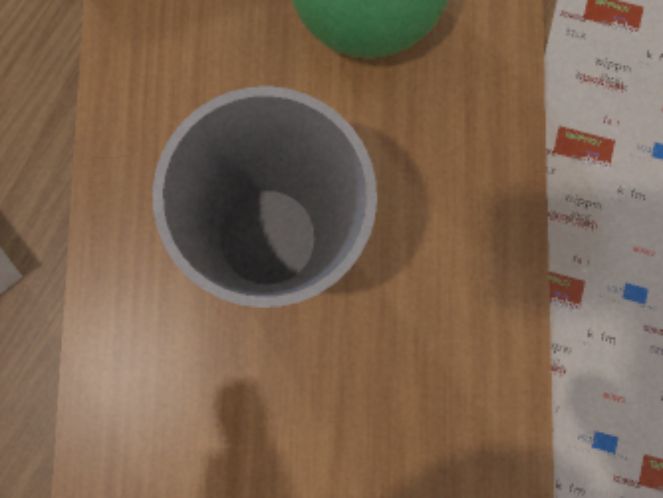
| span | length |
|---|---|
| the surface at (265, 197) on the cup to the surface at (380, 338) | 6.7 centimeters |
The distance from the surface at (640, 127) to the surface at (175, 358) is 19.7 centimeters.
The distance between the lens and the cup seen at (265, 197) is 29.7 centimeters.
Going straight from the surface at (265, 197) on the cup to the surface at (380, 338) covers 6.7 centimeters.
